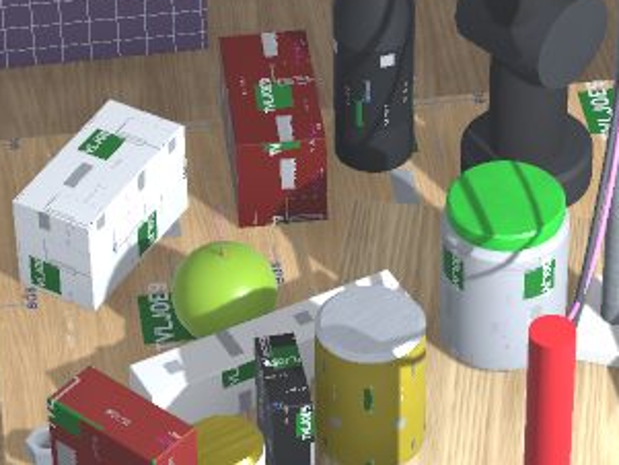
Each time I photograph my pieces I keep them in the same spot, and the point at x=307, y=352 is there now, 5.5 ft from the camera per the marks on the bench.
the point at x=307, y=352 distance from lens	5.5 ft
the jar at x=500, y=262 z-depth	5.4 ft
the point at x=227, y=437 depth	5 ft
